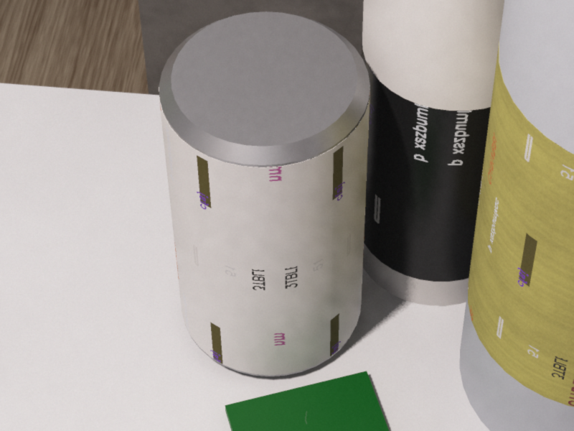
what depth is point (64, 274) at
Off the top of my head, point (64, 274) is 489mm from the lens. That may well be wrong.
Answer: 604mm
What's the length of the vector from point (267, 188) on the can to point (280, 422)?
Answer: 105mm
